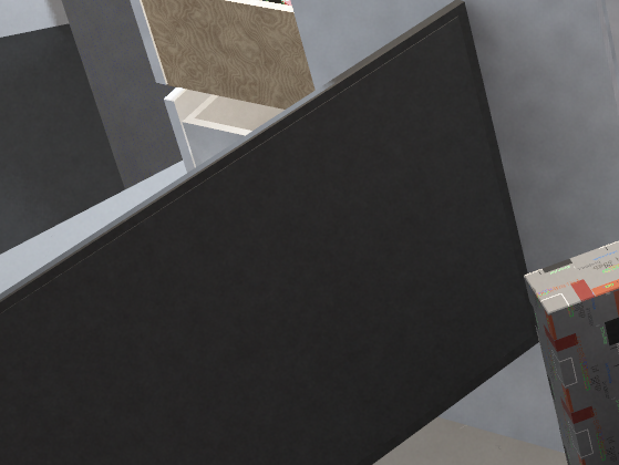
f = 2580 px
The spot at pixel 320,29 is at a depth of 6.8 ft.
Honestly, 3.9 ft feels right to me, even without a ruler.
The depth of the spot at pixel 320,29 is 6.8 ft.
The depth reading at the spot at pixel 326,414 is 6.6 ft.
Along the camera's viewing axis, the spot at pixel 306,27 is 6.8 ft out.
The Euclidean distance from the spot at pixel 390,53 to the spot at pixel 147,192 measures 2.7 ft.
